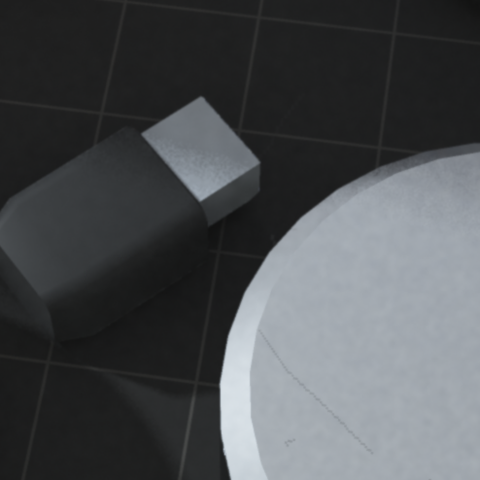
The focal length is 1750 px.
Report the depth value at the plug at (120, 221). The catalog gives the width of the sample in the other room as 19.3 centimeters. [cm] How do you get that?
Actual size: about 2.5 cm
Endpoints: (86, 151), (172, 282)
Size in the image = sqrt((172 - 86)^2 + (282 - 151)^2) = 157 px
Distance = focal length * actual size / size in the image = 1750 * 2.5 / 157 = 27.9 cm
